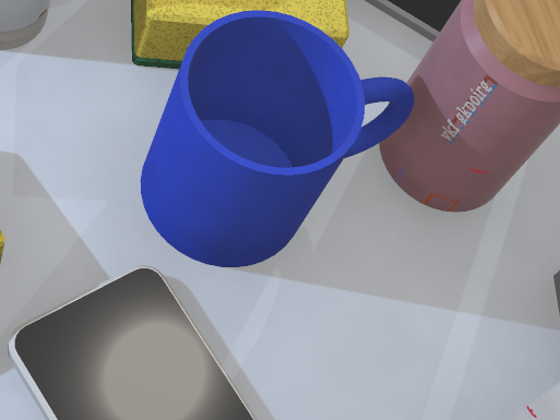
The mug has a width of 69 mm.
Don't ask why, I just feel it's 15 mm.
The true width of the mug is 69 mm.
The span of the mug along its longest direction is 109 mm.
